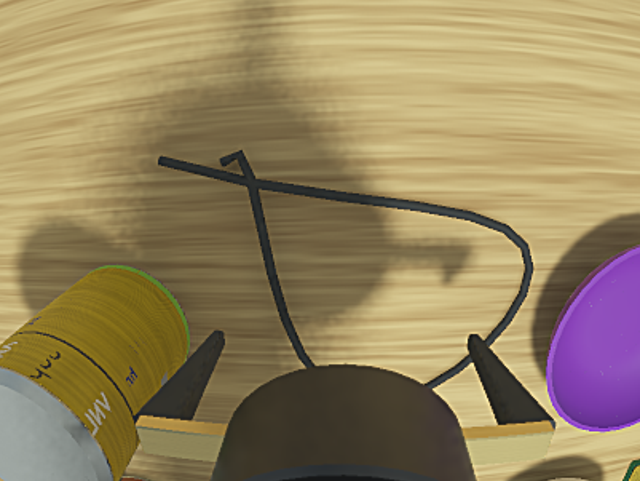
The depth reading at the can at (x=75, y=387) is 0.139 m.
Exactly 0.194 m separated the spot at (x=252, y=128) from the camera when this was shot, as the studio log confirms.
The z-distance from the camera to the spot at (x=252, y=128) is 0.194 m.
